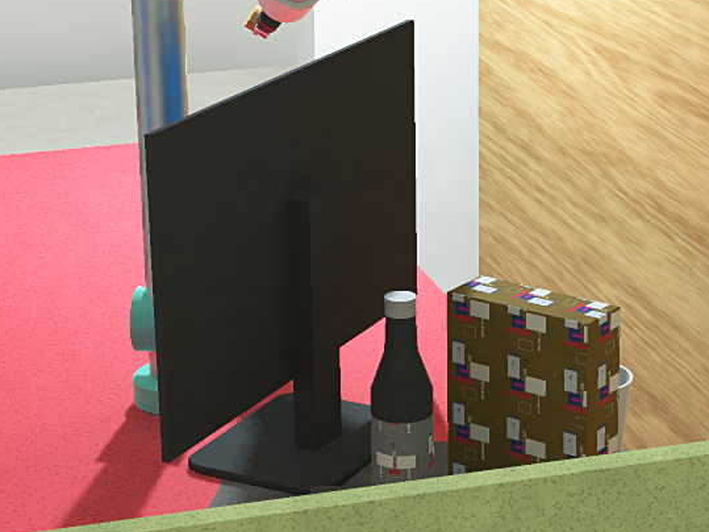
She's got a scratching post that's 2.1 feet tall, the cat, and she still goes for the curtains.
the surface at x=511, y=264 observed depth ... 11.4 feet
